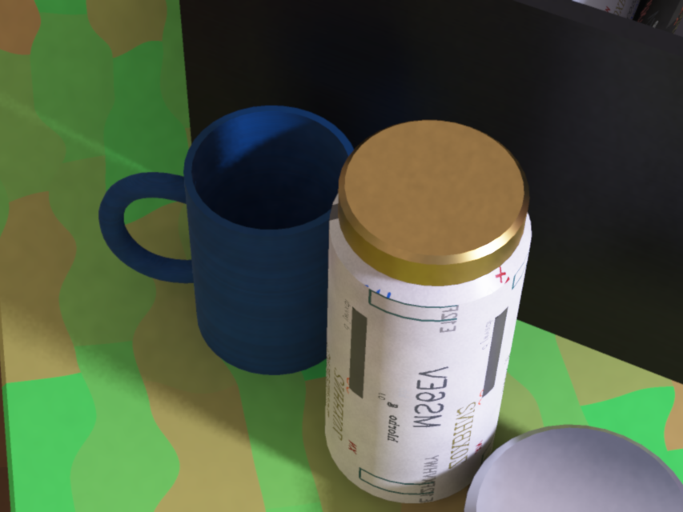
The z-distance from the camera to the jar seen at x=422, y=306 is 0.48 m.
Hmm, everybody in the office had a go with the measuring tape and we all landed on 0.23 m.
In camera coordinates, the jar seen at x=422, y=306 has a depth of 0.23 m.
